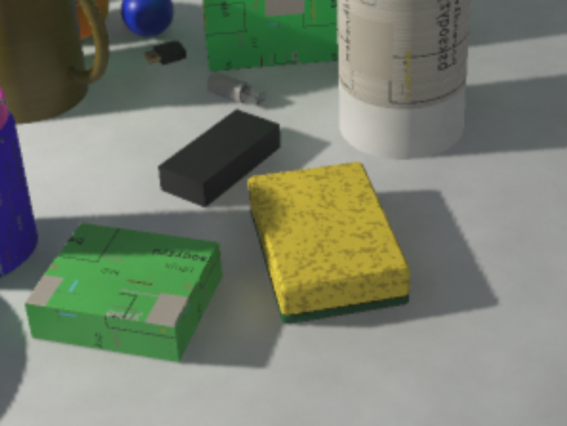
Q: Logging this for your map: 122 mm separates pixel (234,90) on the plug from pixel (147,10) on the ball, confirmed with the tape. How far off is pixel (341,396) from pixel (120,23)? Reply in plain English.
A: 468 mm
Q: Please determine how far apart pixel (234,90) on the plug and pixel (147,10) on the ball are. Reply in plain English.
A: 122 mm
